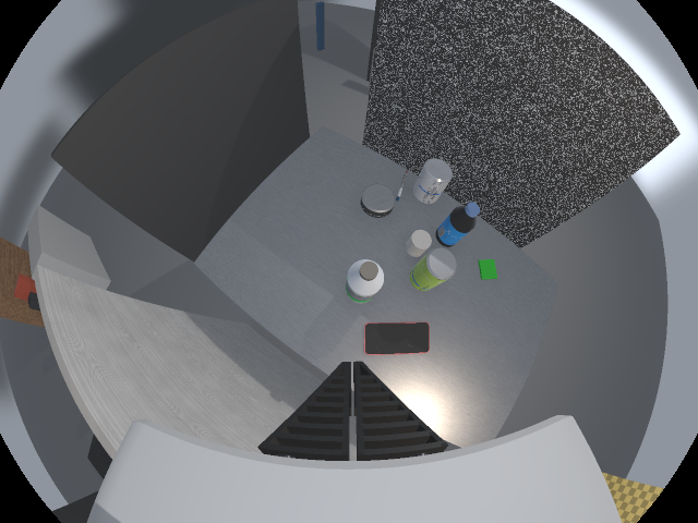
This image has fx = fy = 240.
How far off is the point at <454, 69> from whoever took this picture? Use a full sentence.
Along the camera's viewing axis, the point at <454, 69> is 52.6 cm out.

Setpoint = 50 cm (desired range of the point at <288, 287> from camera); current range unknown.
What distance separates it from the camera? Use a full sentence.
The camera sees the point at <288, 287> at a depth of 53.1 cm.

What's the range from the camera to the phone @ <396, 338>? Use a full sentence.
The camera sees the phone @ <396, 338> at a depth of 50 cm.

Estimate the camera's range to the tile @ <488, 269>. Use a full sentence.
The z-distance from the camera to the tile @ <488, 269> is 56 cm.

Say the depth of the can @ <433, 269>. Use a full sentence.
The z-distance from the camera to the can @ <433, 269> is 43 cm.

